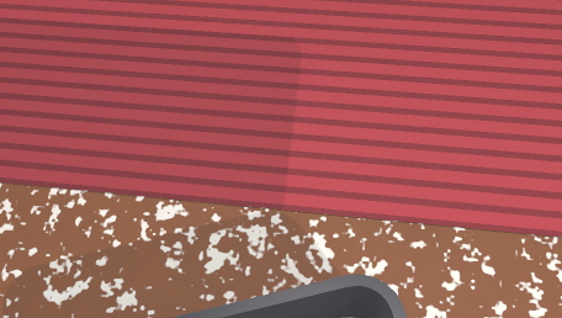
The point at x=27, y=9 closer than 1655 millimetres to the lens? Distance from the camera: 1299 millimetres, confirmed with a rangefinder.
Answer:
Yes.
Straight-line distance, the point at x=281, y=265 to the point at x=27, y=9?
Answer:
1069 millimetres.
